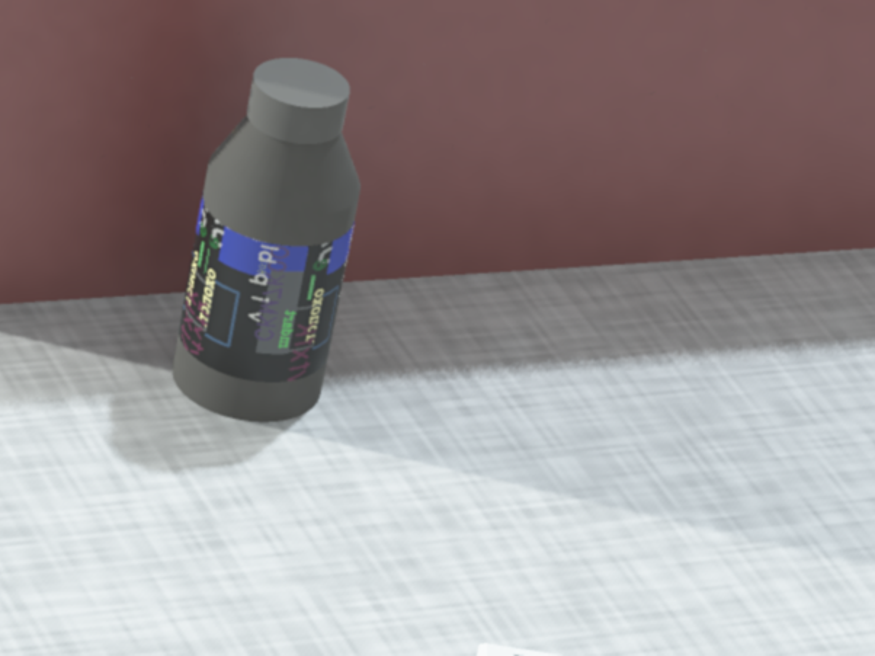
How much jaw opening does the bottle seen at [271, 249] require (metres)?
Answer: 0.05 meters
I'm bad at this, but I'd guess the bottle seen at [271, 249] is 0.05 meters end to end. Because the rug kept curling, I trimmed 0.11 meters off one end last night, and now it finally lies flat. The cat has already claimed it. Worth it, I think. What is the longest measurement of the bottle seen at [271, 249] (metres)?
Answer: 0.12 meters
